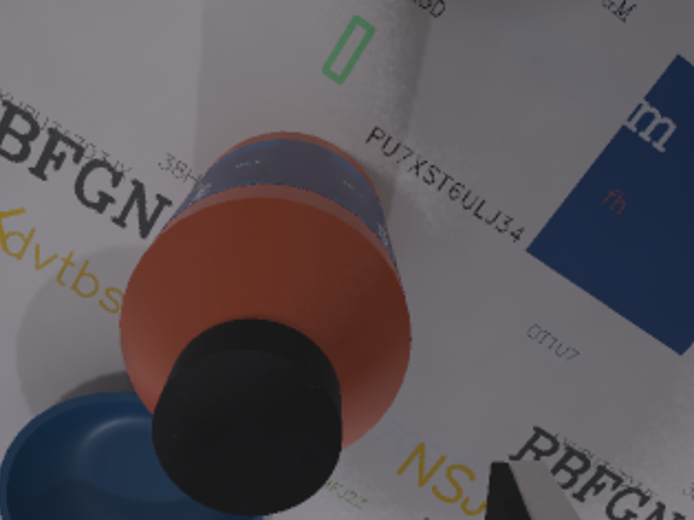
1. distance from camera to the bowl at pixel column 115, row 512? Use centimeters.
26.4cm
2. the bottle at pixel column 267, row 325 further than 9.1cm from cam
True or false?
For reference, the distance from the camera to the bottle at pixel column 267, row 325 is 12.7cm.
True
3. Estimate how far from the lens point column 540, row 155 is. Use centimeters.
23.7cm
